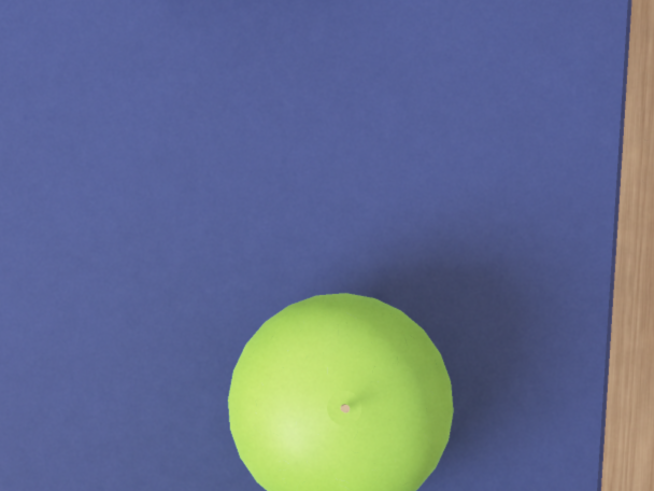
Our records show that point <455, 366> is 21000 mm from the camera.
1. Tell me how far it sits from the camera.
About 477 mm, going by the photo. Is 21000 mm a typo?
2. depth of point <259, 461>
418 mm
